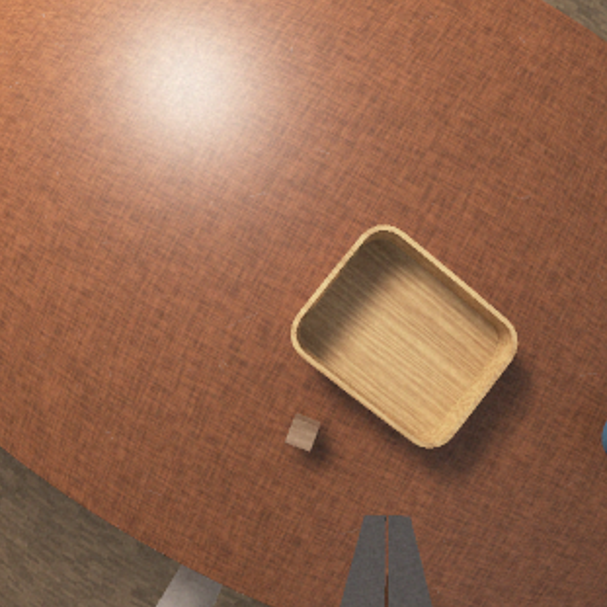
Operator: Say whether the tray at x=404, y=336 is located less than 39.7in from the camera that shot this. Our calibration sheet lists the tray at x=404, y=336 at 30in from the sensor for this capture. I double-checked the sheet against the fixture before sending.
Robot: yes
